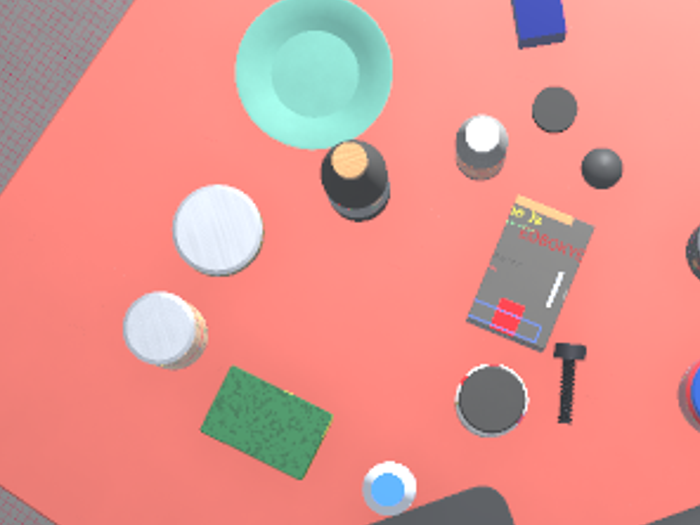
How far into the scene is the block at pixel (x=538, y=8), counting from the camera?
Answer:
Approximately 2.24 meters.
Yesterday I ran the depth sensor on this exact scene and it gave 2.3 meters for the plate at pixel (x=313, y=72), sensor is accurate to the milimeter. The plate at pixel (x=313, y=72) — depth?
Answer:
2.3 meters.
